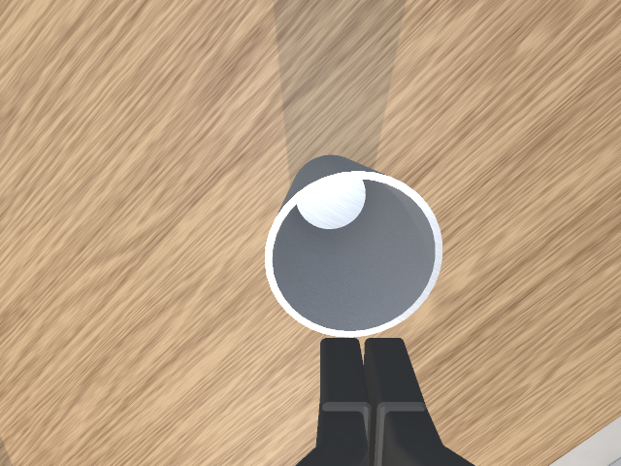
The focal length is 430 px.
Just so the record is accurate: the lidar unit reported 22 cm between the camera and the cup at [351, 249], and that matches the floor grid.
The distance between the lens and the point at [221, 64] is 21.8 cm.
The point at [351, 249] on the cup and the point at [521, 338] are 14.4 cm apart.
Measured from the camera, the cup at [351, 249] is 22 cm away.
